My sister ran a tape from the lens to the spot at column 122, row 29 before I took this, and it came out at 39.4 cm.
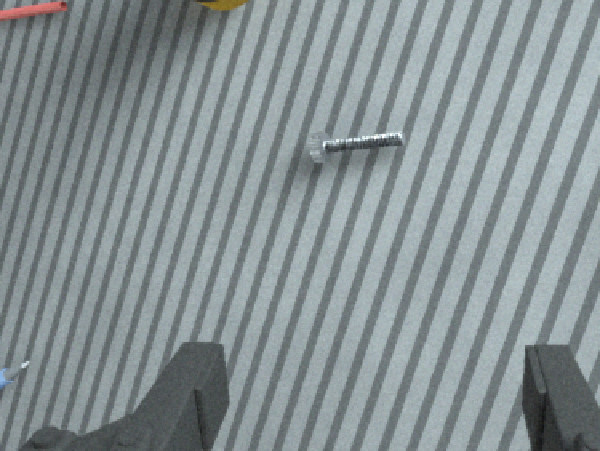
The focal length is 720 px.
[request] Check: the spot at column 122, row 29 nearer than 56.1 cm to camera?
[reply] yep
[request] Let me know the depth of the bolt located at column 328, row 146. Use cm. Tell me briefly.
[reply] 32.9 cm from the camera.
